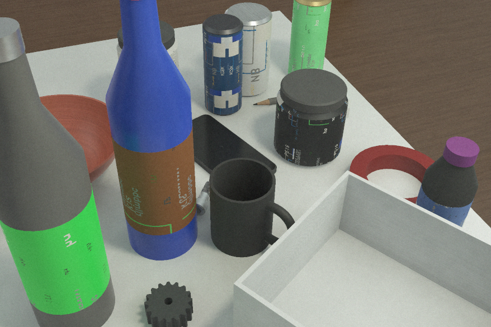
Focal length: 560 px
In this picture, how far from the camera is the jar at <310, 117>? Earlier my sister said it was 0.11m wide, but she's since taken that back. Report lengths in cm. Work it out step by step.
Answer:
Physical size ≈ 8.4 cm
Opposite edges: (275, 111), (344, 123)
Size in pixels = √((344 − 275)² + (123 − 111)²) = 70 px
Depth = focal length × physical size ÷ size in pixels = 560 × 8.4 ÷ 70 = 67.2 cm
